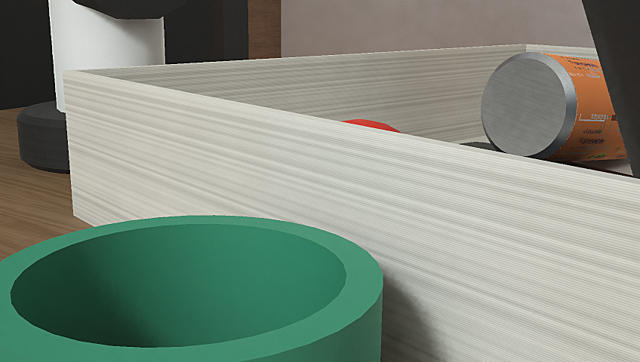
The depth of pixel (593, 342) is 160 mm.
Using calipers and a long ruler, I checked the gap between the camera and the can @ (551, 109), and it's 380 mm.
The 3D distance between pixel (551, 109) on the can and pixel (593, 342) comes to 253 mm.
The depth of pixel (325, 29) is 3137 mm.
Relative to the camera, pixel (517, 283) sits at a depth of 158 mm.
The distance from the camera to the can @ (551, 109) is 380 mm.
